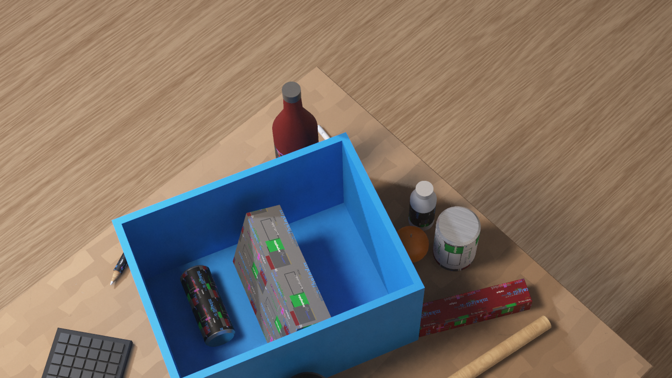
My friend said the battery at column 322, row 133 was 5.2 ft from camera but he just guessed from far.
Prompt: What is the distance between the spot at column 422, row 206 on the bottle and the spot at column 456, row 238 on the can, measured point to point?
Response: 0.3 ft.

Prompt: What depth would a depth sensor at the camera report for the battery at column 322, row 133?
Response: 6.9 ft.

